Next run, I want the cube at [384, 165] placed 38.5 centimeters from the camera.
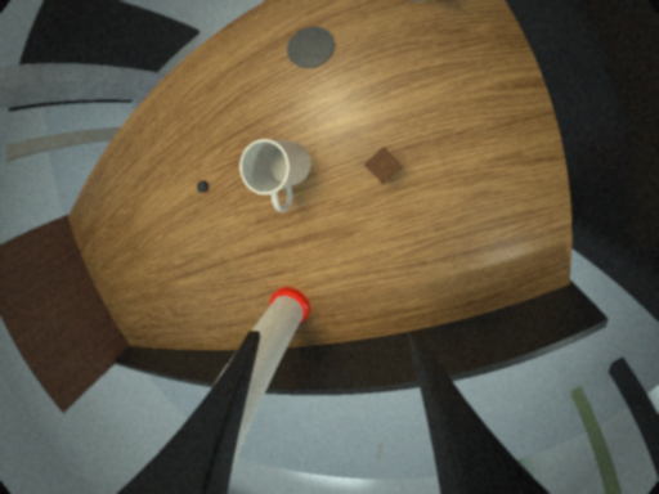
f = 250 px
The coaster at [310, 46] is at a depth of 33.2 centimeters.
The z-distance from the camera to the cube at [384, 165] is 34.9 centimeters.
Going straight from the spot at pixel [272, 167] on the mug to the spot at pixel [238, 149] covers 8.4 centimeters.
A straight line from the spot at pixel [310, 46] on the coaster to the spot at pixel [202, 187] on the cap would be 34.8 centimeters long.
